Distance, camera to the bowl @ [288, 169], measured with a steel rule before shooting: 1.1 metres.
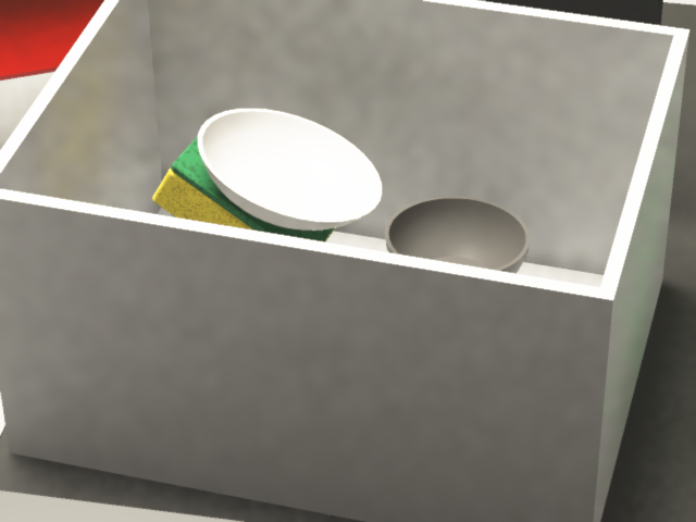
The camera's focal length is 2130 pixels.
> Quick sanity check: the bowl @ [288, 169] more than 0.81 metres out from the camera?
yes
